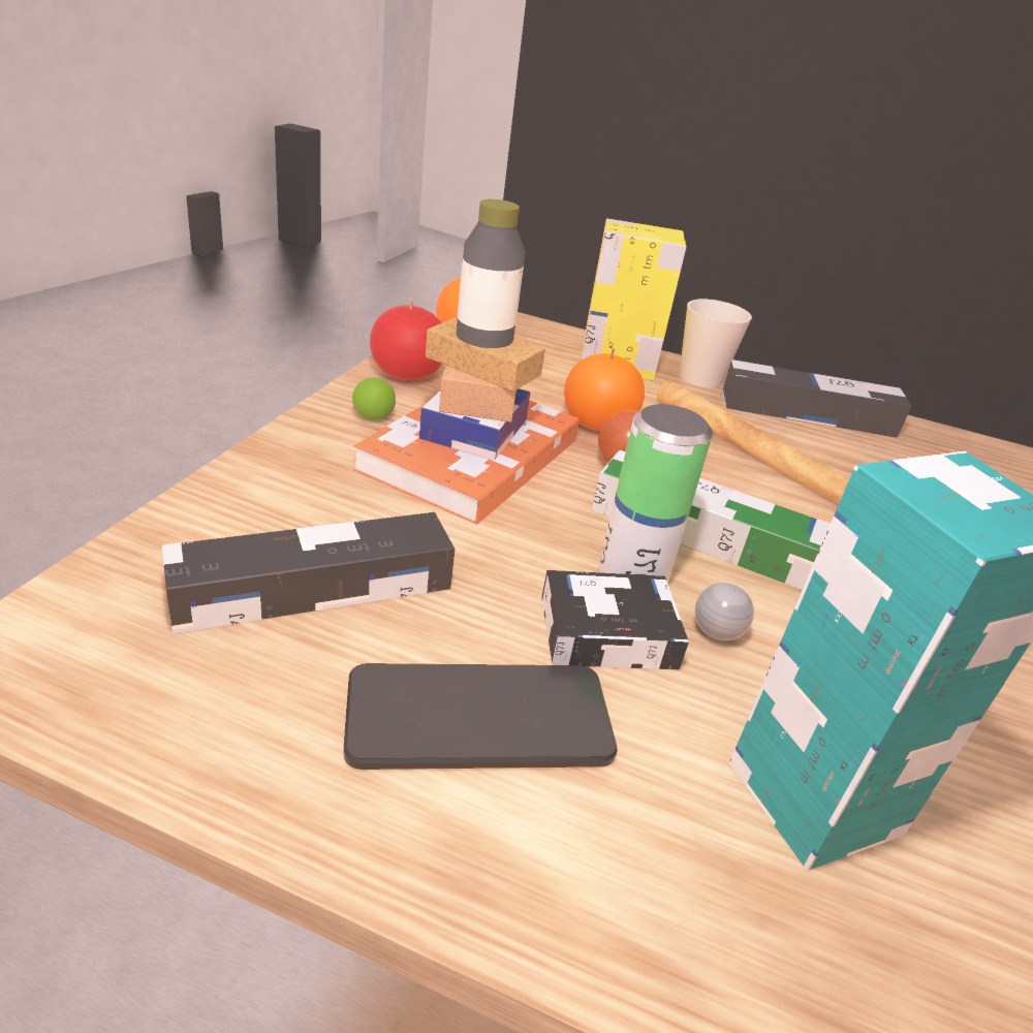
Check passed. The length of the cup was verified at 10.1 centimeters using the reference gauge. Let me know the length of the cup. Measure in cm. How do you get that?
True span ~ 10.1 cm (your figure)
So the length is 10.1 cm.
